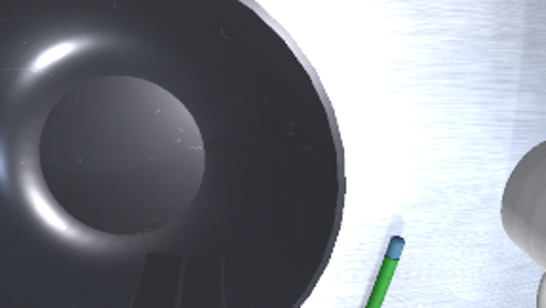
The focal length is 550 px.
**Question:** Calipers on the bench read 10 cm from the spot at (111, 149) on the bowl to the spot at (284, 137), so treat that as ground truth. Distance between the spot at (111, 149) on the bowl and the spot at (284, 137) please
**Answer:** It comes to 10 cm.

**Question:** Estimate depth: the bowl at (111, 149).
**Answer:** The camera is 31 cm from the bowl at (111, 149).

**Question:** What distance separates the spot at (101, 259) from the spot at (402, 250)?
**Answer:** 19 cm

